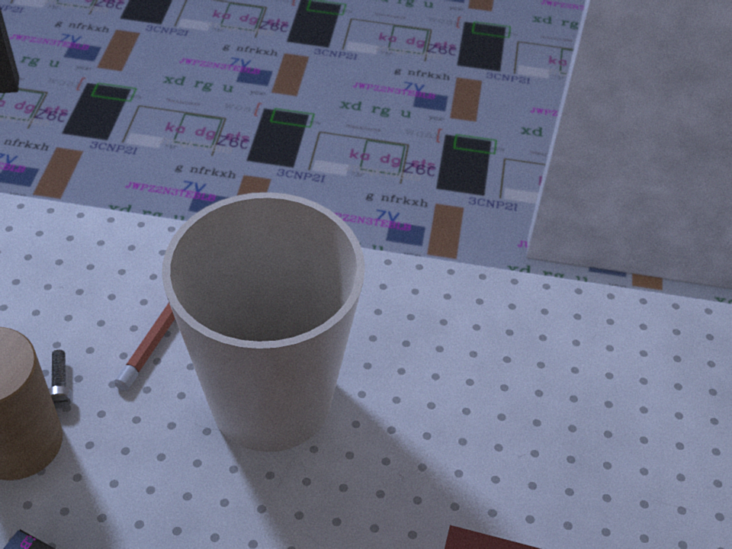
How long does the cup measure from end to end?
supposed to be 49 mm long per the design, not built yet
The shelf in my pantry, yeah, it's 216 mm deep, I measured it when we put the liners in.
It measures roughly 106 mm.
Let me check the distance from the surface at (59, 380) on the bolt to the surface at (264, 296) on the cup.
My estimate is 97 mm.
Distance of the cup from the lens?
About 455 mm.
